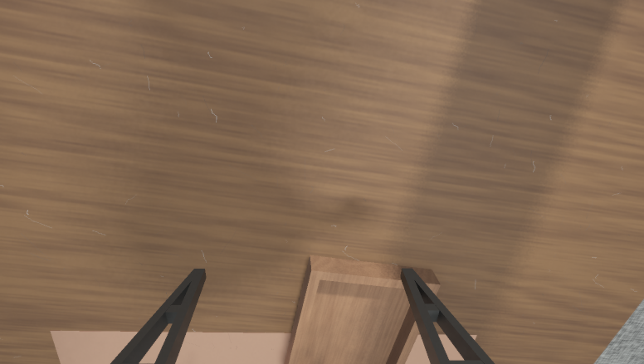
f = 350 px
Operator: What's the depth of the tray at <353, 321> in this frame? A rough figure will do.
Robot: Maybe 29 cm.
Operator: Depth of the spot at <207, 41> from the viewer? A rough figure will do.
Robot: I'd say 19 cm.
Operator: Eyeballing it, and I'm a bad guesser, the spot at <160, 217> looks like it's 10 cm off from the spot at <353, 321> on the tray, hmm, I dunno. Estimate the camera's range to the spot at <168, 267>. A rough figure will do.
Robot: 25 cm, roughly.
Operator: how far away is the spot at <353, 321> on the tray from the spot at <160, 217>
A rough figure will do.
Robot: It's about 17 cm.
